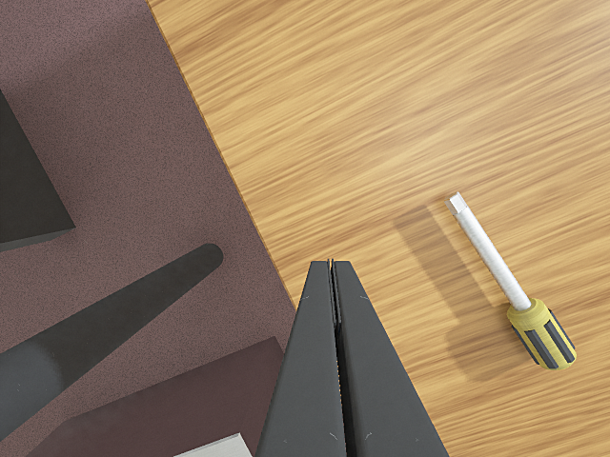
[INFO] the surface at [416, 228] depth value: 22 cm
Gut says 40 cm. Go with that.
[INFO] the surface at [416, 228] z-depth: 22 cm
